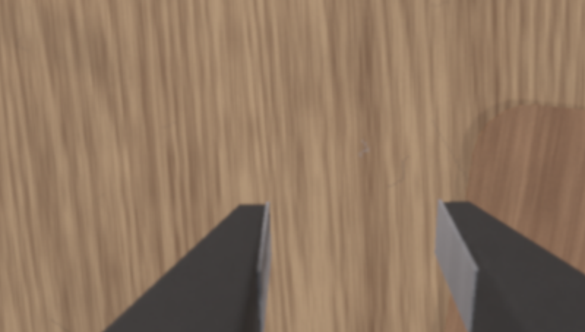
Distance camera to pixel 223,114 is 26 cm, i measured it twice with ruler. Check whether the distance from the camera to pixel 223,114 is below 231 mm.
No.

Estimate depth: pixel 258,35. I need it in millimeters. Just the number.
253

